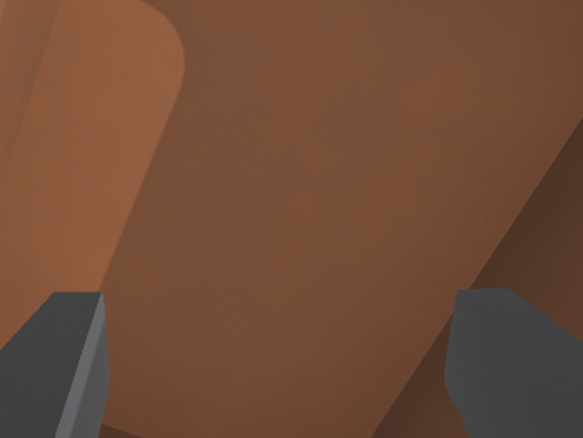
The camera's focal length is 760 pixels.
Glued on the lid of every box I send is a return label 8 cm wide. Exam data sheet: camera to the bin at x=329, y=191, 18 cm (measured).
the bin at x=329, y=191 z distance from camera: 18 cm
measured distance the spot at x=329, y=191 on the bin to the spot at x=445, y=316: 4.5 cm
